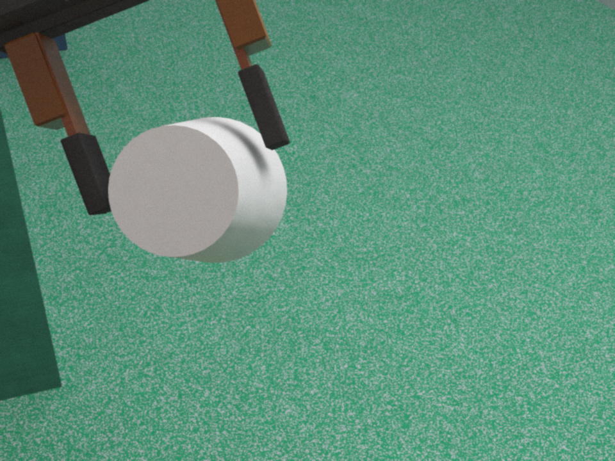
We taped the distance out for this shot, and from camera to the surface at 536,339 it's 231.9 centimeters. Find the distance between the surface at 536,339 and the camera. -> The camera is 231.9 centimeters from the surface at 536,339.
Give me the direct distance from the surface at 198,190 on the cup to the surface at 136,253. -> 217.8 centimeters
